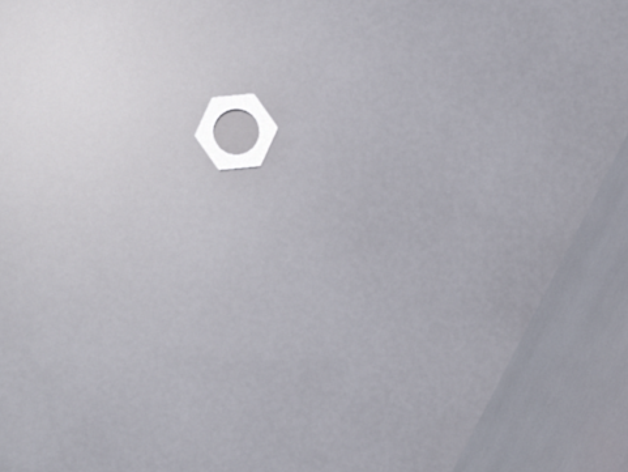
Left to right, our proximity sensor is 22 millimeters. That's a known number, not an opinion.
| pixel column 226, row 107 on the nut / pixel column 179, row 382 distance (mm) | 38 |
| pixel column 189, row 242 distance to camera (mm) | 371 |
